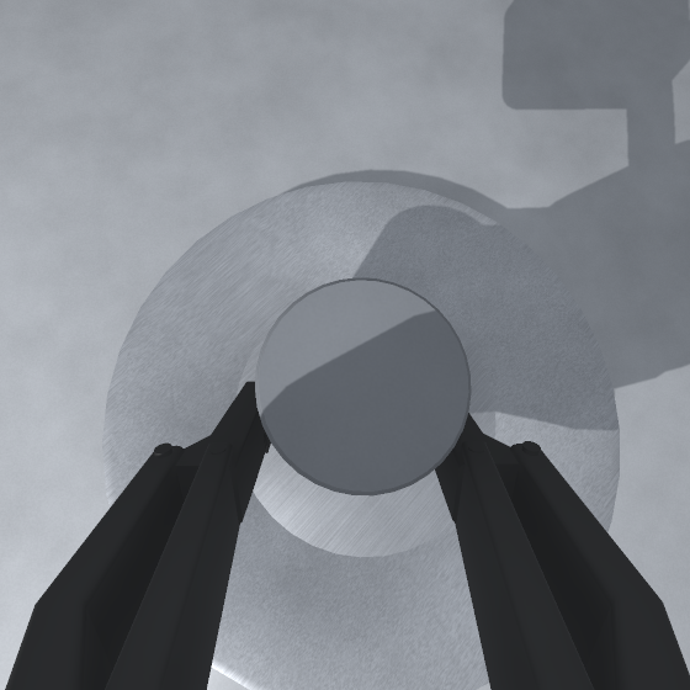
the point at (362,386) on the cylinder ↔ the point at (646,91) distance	26.5 centimeters
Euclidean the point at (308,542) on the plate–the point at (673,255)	23.5 centimeters
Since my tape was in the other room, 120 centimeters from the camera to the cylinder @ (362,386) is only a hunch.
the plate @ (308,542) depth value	14.9 centimeters
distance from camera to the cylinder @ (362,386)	8.9 centimeters
